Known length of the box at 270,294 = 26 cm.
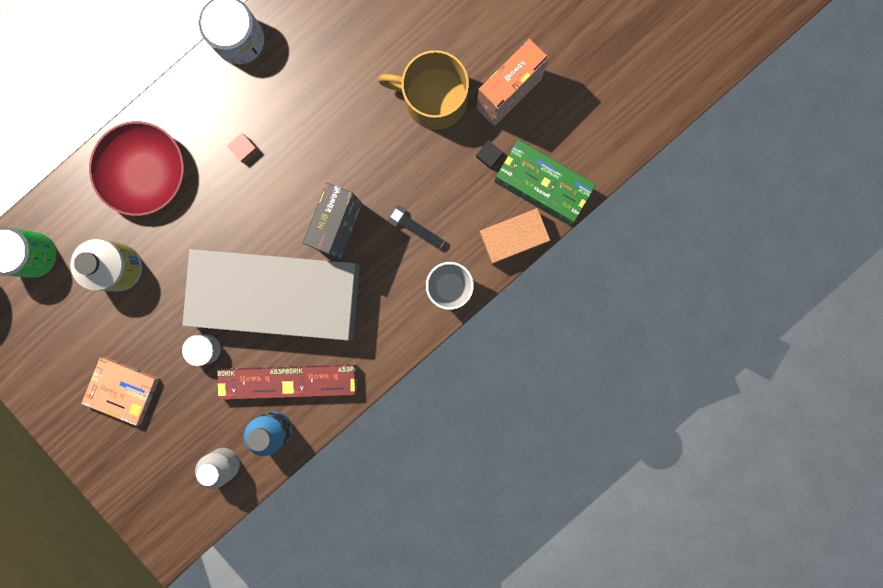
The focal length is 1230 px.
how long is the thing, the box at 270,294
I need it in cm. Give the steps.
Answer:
Physical span ≈ 26.0 cm, as given
So the length is 26.0 cm.
